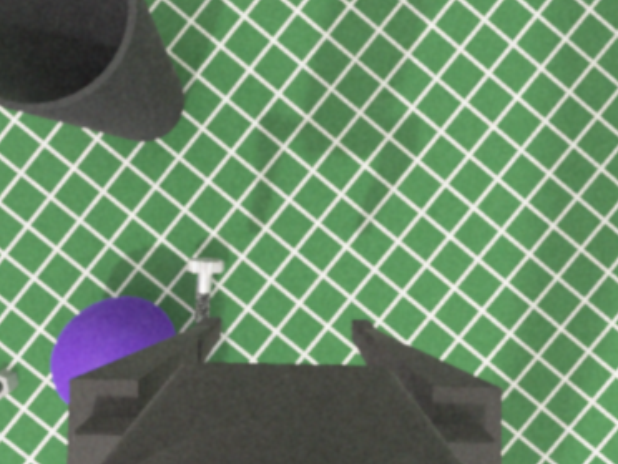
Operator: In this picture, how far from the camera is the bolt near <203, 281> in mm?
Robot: 200 mm
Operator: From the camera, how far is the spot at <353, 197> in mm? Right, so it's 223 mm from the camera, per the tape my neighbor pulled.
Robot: 223 mm
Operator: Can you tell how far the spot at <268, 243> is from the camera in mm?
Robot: 219 mm
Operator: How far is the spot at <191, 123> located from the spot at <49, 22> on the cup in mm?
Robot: 88 mm
